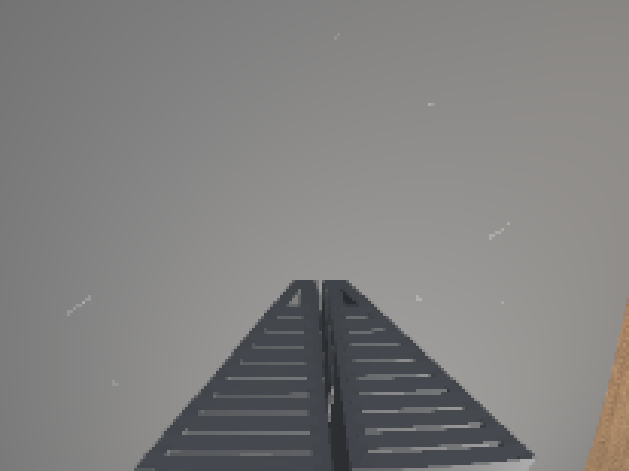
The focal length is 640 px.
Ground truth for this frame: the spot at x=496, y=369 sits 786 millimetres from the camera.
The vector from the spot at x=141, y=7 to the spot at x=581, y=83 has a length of 485 millimetres.
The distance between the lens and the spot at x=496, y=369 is 786 millimetres.
